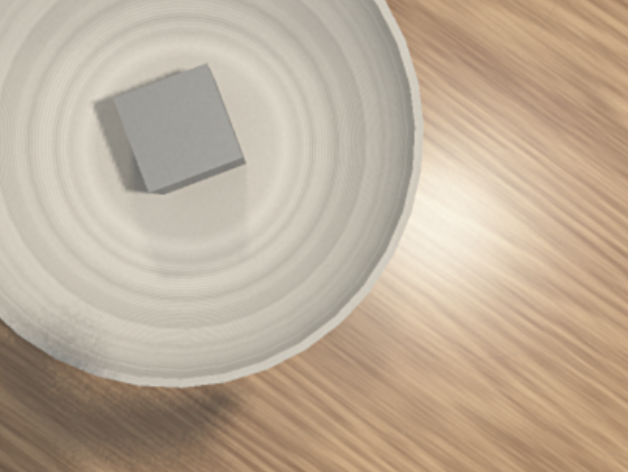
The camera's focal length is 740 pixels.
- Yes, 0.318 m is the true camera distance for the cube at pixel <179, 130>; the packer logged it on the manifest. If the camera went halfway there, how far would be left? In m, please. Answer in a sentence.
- That would be 0.159 m.
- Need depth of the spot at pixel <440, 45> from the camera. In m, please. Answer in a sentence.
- The distance between the lens and the spot at pixel <440, 45> is 0.372 m.
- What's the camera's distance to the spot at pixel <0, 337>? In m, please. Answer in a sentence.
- The depth of the spot at pixel <0, 337> is 0.365 m.
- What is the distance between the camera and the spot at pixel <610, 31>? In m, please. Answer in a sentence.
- The camera is separated from the spot at pixel <610, 31> by 0.376 m.
